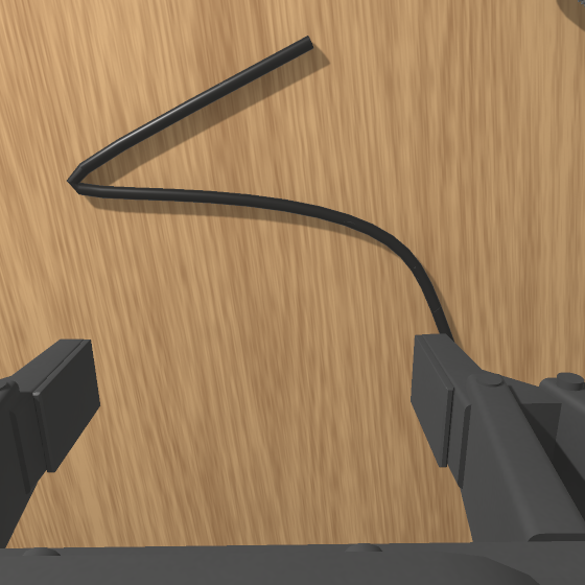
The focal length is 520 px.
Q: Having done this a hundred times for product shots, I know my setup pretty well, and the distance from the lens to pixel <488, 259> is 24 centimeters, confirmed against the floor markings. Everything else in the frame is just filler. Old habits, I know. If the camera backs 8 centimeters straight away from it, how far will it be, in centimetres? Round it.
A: 32 centimeters
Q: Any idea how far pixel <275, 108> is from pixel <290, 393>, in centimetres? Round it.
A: 13 centimeters
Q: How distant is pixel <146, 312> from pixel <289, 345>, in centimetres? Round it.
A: 7 centimeters
